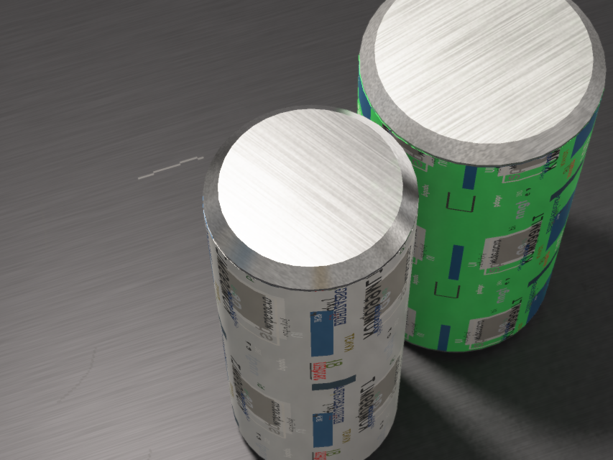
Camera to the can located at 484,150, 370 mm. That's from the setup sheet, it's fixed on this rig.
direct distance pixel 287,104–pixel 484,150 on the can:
164 mm.
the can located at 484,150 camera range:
370 mm.
